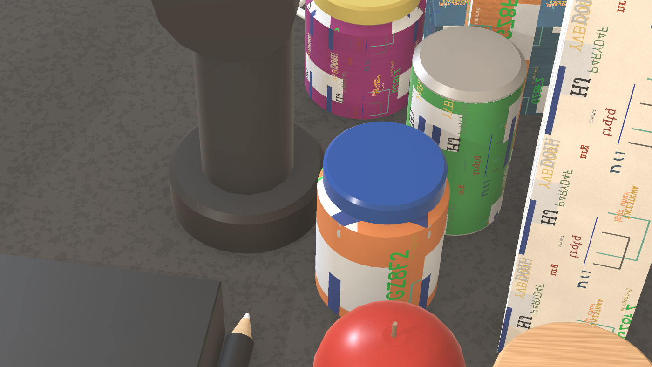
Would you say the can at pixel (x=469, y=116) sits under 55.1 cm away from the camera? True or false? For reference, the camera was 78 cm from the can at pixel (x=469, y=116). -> False.
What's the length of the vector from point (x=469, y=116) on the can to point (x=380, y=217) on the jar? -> 10.3 cm.
